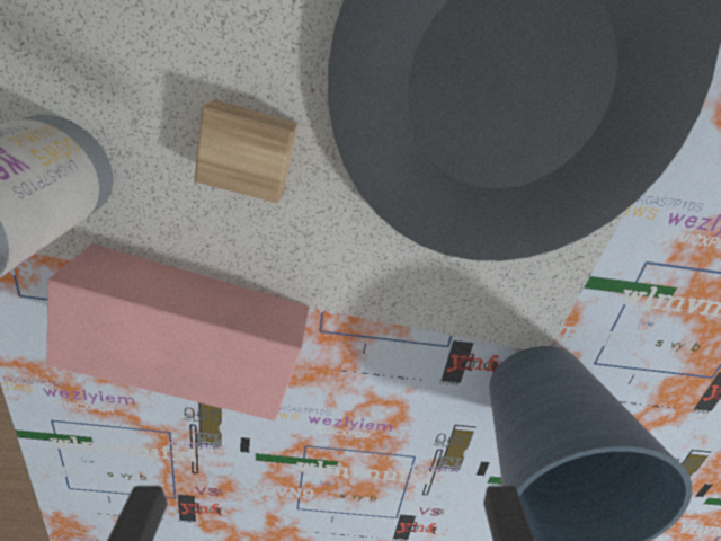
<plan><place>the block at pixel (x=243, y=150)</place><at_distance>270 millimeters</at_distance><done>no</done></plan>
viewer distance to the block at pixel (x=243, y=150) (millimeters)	208
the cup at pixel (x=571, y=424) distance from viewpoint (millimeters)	223
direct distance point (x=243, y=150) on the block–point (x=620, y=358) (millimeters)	270
